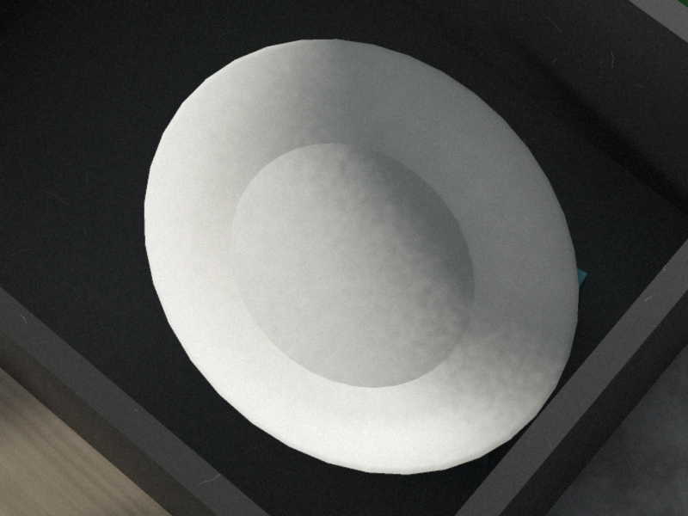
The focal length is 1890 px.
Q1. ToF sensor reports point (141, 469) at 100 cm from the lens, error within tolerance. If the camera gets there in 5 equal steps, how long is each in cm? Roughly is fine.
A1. 20 cm.

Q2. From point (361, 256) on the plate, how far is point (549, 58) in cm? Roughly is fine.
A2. About 18 cm.

